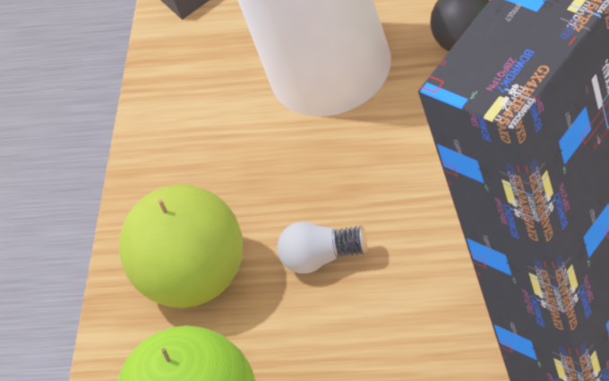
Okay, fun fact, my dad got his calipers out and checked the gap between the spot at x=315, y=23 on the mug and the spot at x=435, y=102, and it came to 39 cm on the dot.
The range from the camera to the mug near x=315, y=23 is 173.8 cm.
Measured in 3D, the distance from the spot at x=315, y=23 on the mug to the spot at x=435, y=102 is 39 cm.
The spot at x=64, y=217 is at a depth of 296 cm.
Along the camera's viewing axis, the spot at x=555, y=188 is 139 cm out.
